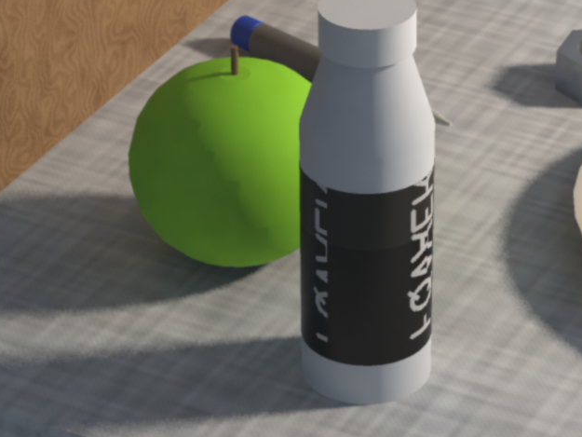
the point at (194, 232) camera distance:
96.3 cm
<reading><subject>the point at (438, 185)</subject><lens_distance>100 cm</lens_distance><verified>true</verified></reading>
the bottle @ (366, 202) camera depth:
85 cm
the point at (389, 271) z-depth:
86.4 cm
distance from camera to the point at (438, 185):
100 cm
